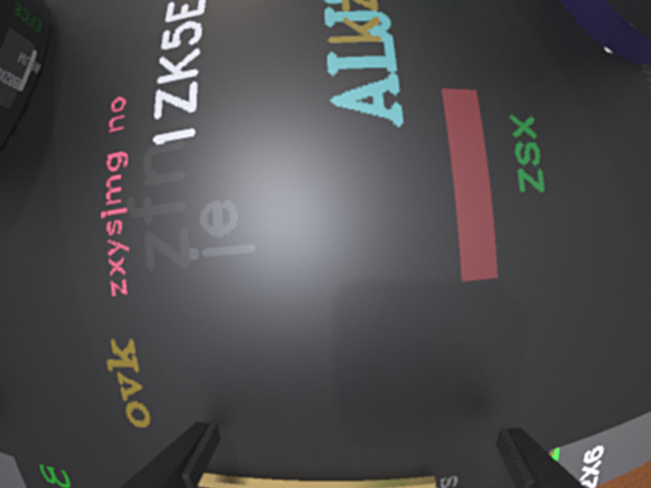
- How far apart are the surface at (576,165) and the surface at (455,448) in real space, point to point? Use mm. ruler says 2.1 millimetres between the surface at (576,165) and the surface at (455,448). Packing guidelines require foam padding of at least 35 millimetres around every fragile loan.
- I think there's been a mix-up: it looks like 82 millimetres, not 2.1 millimetres.
